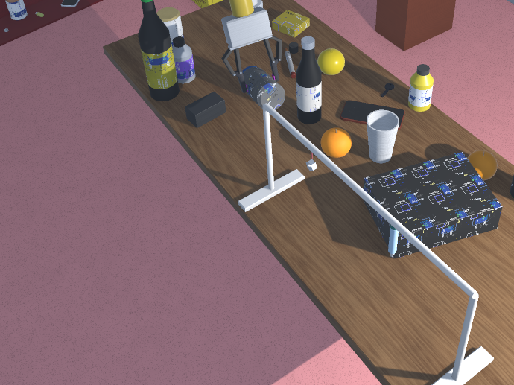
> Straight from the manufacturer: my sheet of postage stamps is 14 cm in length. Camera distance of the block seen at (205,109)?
~173 cm
